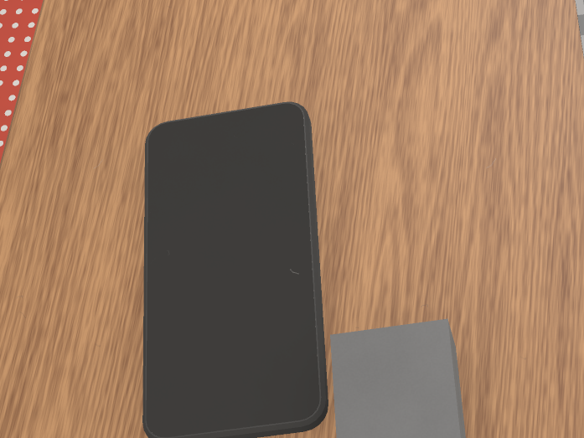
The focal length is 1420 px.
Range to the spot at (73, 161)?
61.8 cm
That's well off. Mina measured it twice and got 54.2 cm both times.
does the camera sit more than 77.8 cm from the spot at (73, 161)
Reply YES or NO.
NO
